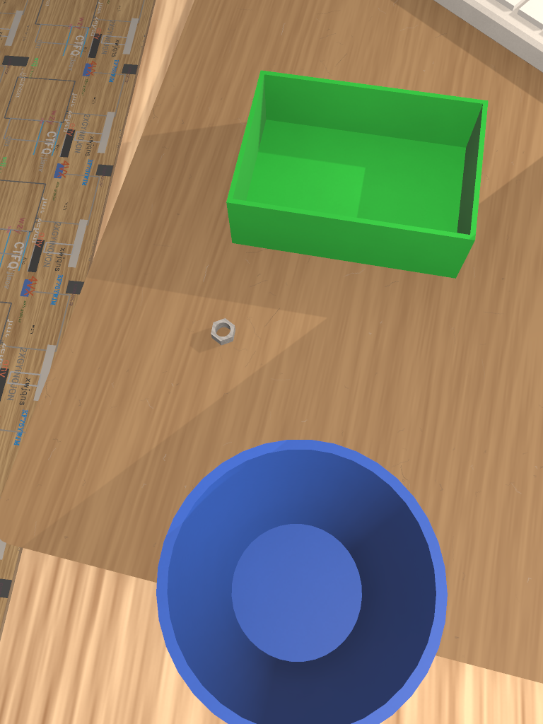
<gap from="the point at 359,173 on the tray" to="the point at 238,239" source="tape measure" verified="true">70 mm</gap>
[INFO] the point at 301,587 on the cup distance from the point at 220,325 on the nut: 117 mm
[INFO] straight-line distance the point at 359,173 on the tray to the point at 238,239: 70 mm
